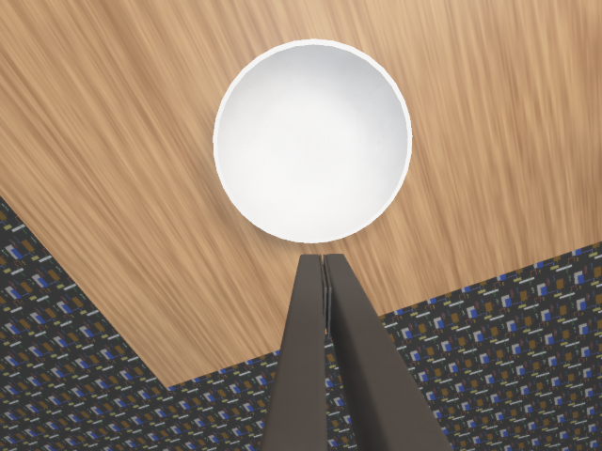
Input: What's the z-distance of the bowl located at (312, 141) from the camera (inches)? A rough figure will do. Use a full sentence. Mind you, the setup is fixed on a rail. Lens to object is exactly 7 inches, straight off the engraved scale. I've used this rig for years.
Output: The scene depth at the bowl located at (312, 141) is 7 inches.
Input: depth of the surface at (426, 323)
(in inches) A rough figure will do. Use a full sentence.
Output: The distance between the lens and the surface at (426, 323) is 43 inches.
